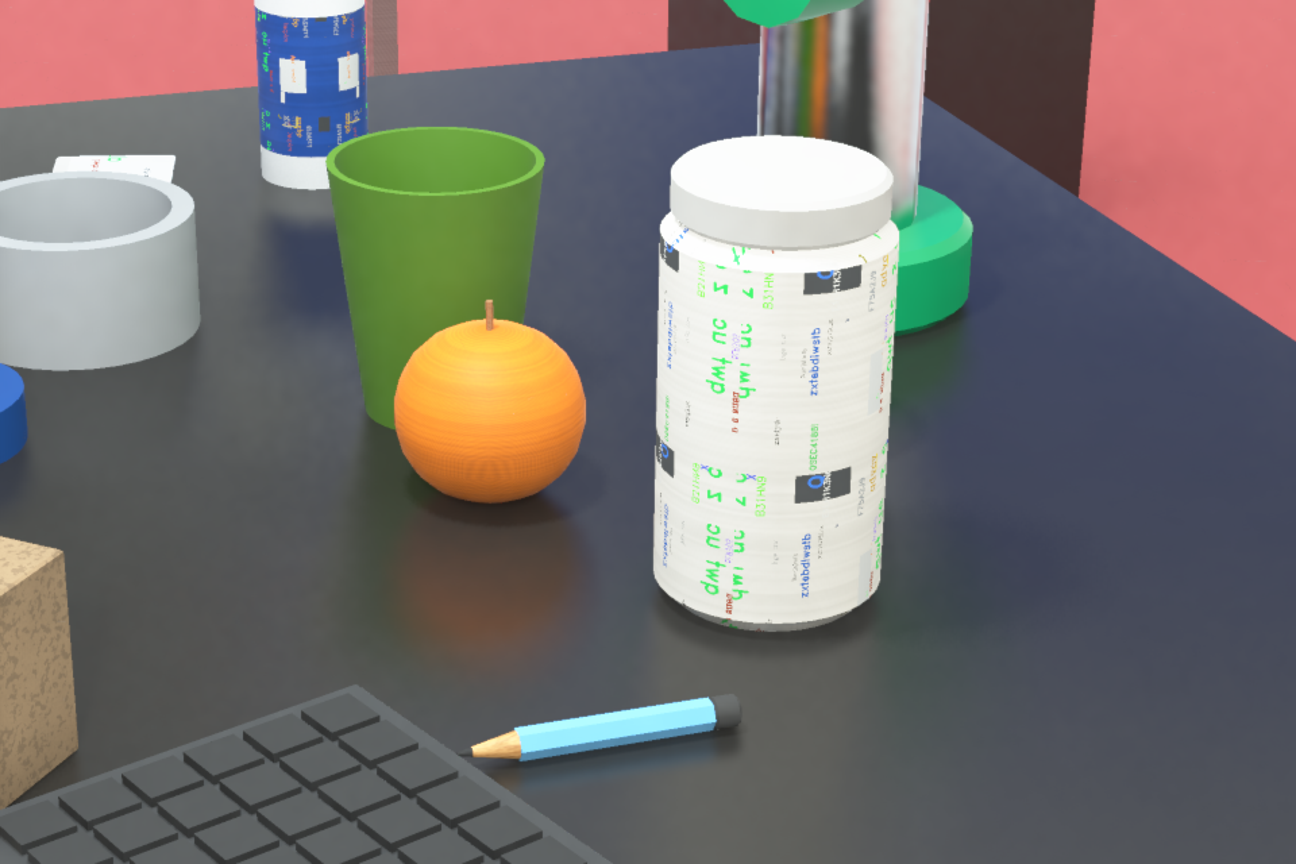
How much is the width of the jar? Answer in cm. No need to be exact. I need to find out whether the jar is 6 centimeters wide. 7
